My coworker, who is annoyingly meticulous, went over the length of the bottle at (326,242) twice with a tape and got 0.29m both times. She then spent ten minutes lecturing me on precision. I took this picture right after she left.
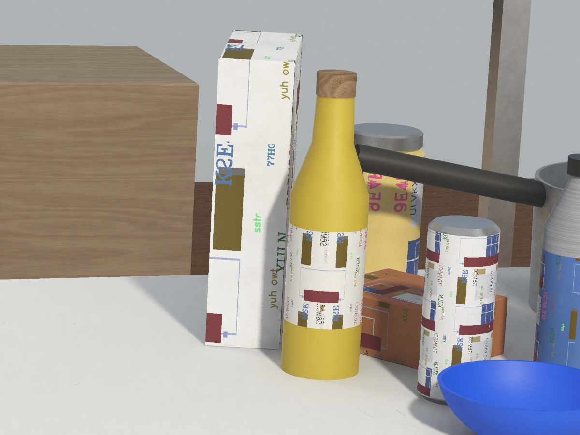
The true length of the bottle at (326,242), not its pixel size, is 0.29m.
